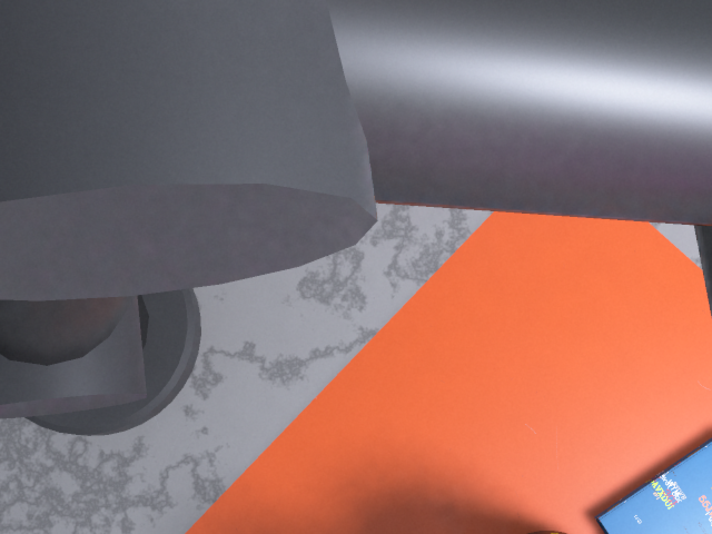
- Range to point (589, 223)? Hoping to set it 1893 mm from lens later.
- 709 mm.
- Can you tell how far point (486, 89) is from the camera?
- 225 mm.
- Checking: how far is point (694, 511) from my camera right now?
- 662 mm.
